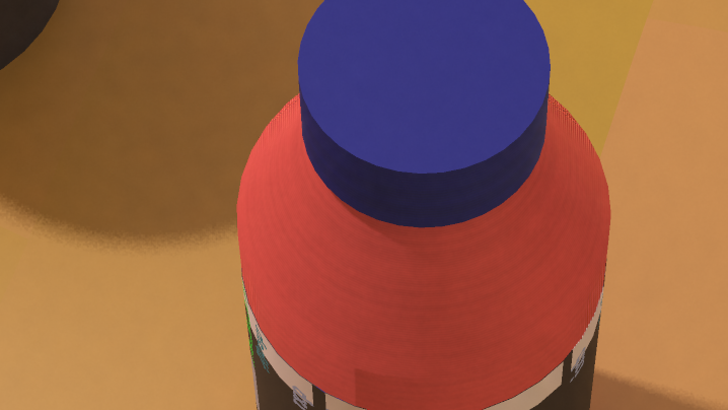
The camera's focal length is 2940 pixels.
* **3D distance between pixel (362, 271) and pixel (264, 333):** 2.8cm
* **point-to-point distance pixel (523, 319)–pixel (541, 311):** 0.3cm
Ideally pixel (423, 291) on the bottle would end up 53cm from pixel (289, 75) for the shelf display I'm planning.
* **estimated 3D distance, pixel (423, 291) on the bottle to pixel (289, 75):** 13cm
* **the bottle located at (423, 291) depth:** 36cm
